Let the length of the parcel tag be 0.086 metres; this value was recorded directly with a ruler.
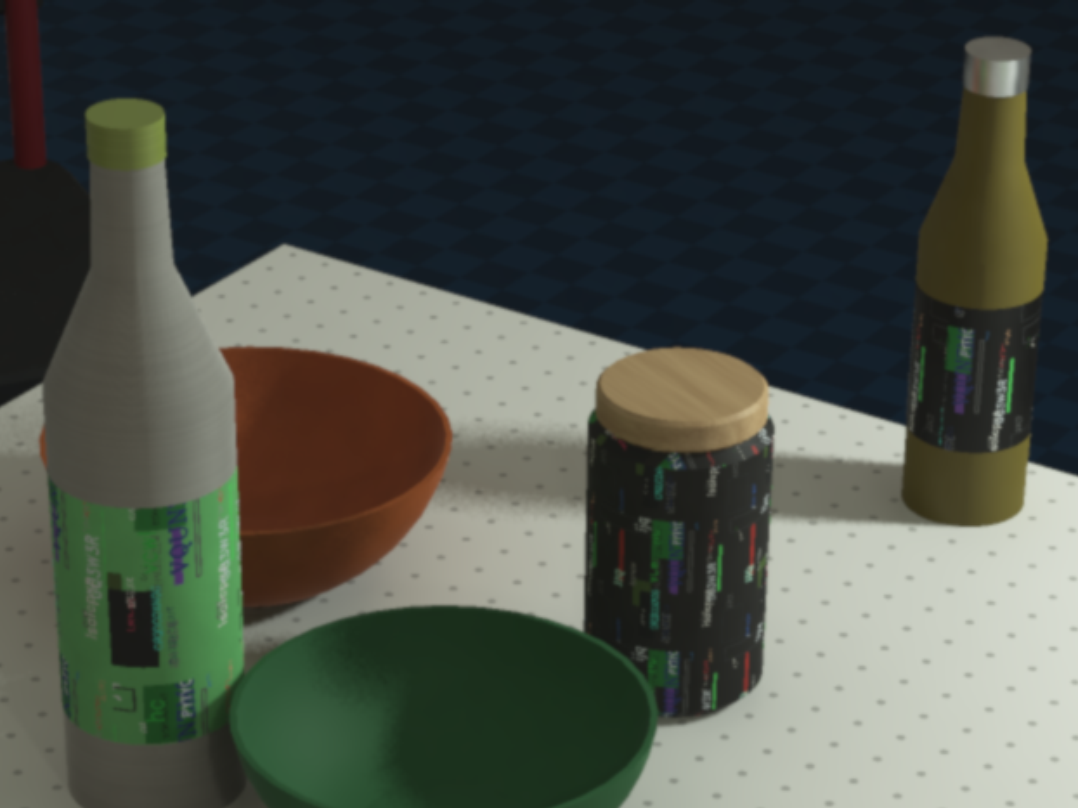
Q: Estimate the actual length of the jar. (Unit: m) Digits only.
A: 0.16
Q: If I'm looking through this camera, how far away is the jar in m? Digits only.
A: 1.61
